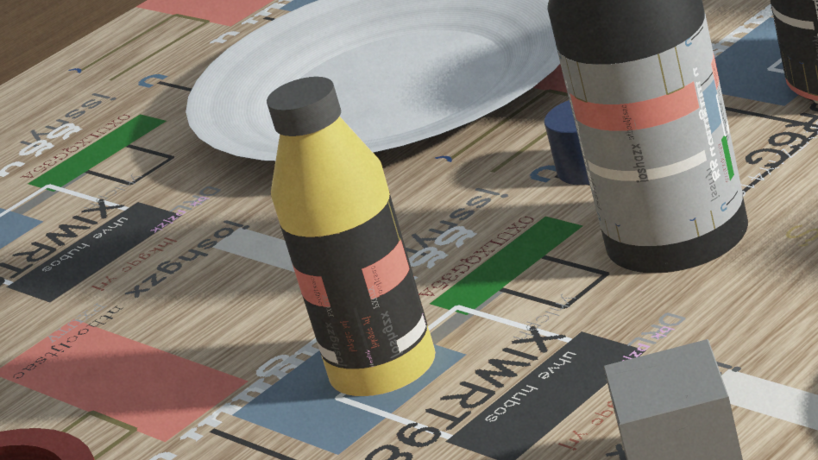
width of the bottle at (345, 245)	5 cm
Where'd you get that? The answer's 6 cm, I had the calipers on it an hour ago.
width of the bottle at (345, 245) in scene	6 cm
